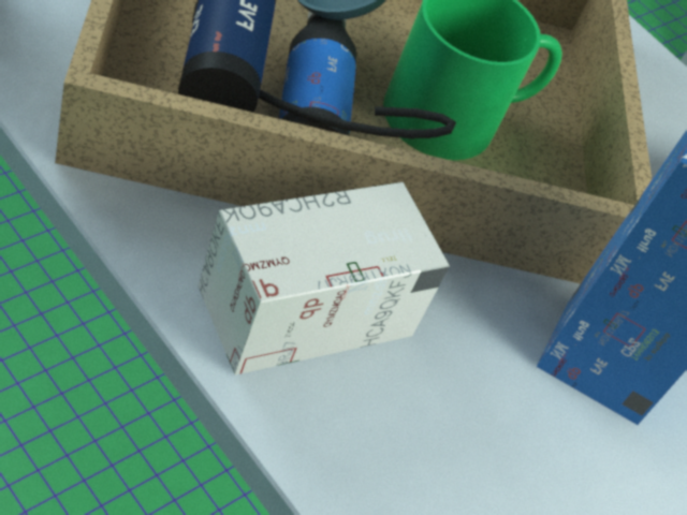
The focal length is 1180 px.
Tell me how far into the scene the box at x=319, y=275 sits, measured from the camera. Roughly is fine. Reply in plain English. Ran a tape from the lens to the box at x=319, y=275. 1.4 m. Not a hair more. According to the information above, 1.4 m.
